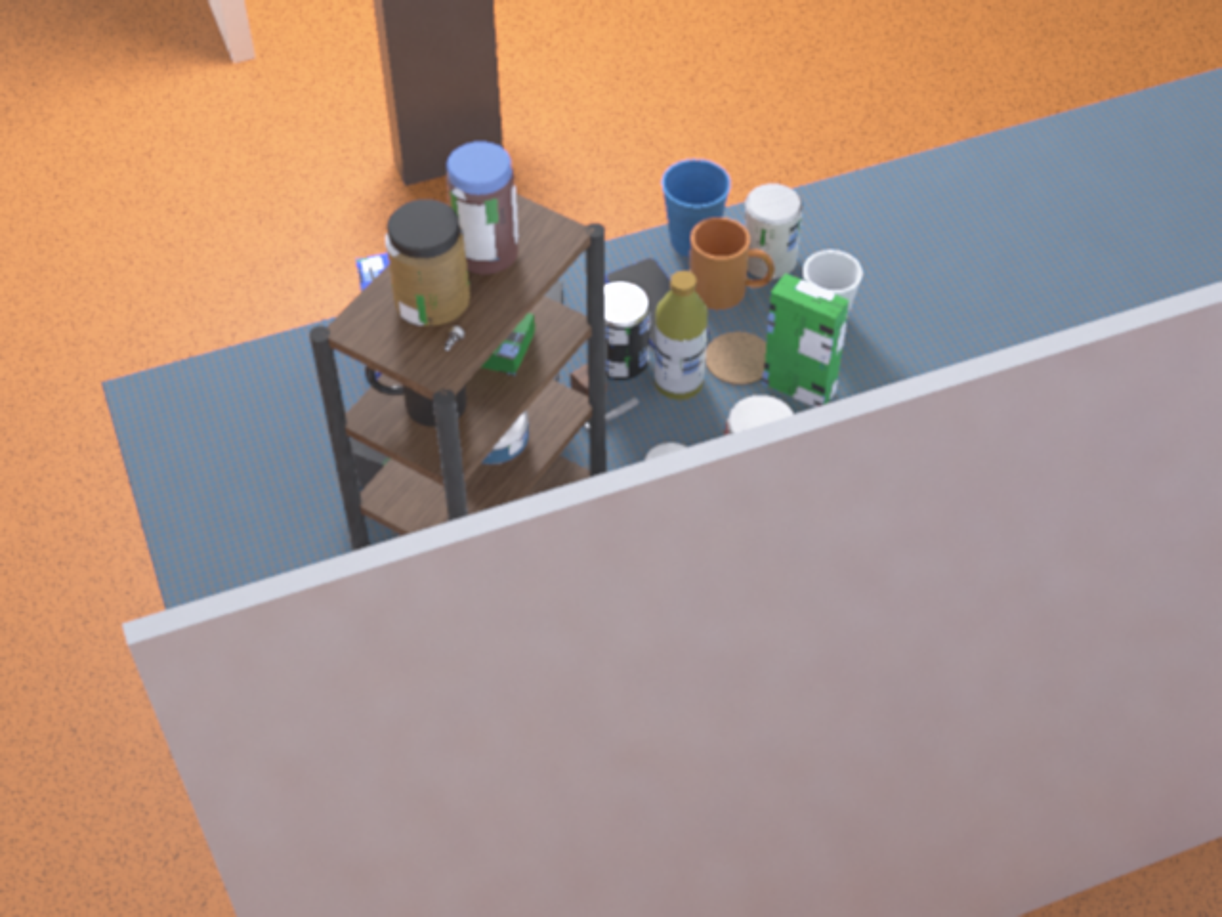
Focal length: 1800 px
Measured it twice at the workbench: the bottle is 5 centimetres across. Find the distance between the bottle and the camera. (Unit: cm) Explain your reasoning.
Real size ≈ 5.0 cm (your figure)
Opposite edges: (655, 334), (704, 337)
Size in pixels = sqrt((704 - 655)^2 + (337 - 334)^2) = 49 px
Depth = focal length * real size / size in pixels = 1800 * 5.0 / 49 = 183.7 cm
